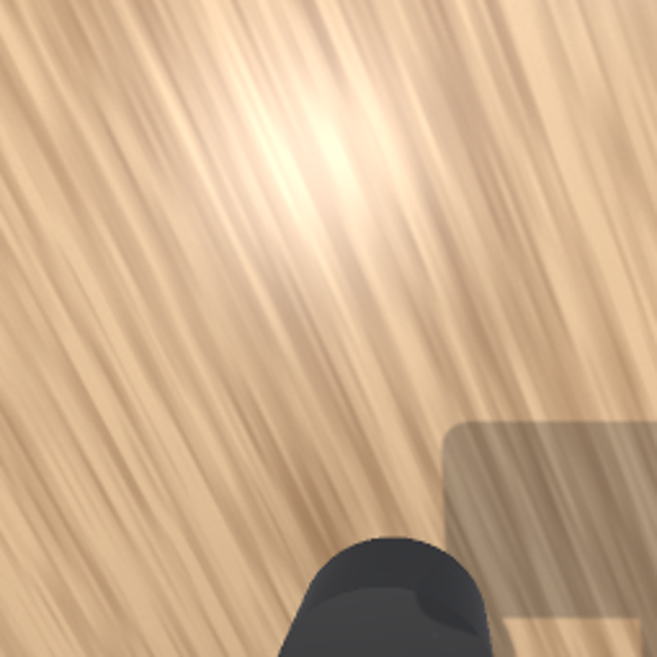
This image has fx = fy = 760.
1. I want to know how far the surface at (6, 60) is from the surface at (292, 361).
7.6 cm
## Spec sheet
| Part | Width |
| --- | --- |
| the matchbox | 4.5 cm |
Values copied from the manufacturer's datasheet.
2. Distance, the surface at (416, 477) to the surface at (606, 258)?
5.8 cm
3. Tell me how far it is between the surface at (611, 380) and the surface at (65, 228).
11.2 cm
